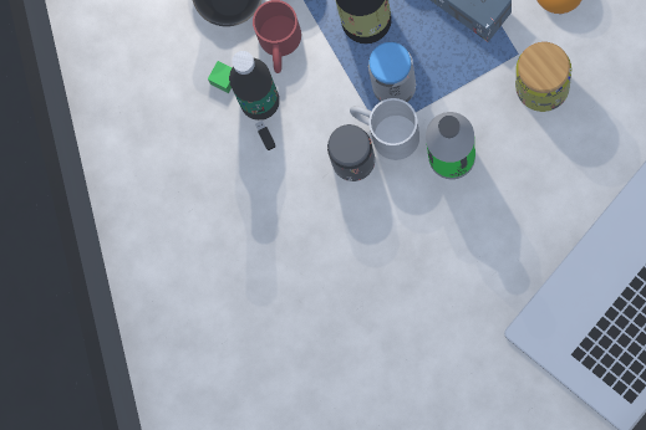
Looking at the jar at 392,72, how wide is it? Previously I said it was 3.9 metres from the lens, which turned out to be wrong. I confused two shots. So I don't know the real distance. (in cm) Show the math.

Distance from the camera ~ 325.5 cm
Opposite edges: (370, 72), (413, 72)
Apparent size = 413 - 370 = 43 px
Focal length ~ 2270 px
Physical size = distance from the camera * apparent size / focal length = 325.5 * 43 / 2270 = 6.2 cm
